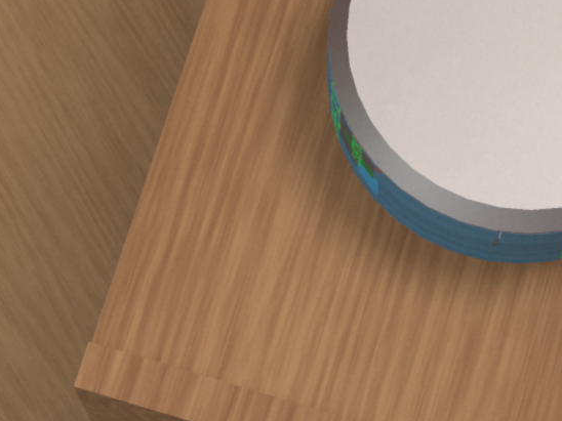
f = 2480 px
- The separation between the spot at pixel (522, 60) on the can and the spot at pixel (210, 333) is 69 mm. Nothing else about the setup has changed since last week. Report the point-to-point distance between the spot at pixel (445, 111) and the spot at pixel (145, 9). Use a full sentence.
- The vector from the spot at pixel (445, 111) to the spot at pixel (145, 9) has a length of 329 mm.
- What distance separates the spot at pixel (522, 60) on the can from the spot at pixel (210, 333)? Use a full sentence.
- Going straight from the spot at pixel (522, 60) on the can to the spot at pixel (210, 333) covers 69 mm.
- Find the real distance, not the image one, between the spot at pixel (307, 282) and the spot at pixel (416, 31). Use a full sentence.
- Going straight from the spot at pixel (307, 282) to the spot at pixel (416, 31) covers 47 mm.
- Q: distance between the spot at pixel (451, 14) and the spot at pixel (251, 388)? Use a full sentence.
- As the crow flies, the spot at pixel (451, 14) to the spot at pixel (251, 388) is 70 mm.
